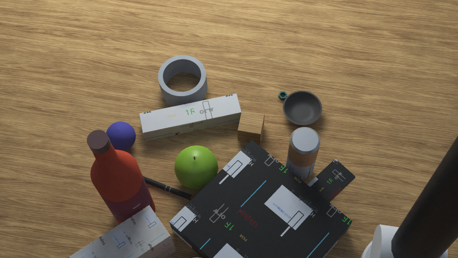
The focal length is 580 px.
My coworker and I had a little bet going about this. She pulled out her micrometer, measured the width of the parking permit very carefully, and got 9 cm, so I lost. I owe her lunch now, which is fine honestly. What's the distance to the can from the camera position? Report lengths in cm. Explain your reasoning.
Real size ≈ 5.0 cm
Opposite edges: (288, 149), (316, 157)
Apparent size = √((316 - 288)² + (157 - 149)²) = 29 px
Depth = focal length × real size / apparent size = 580 × 5.0 / 29 = 100.0 cm
